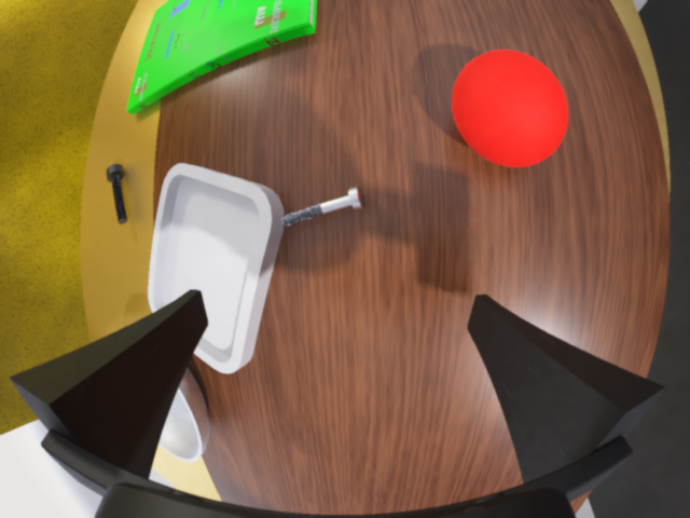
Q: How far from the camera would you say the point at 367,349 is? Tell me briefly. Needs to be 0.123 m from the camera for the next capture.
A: Approximately 0.138 m.
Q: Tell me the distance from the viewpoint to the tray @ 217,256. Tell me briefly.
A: 0.161 m or so.
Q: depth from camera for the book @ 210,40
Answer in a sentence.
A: I'd say 0.143 m.
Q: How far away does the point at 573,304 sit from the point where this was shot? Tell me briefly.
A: About 0.102 m from the camera.
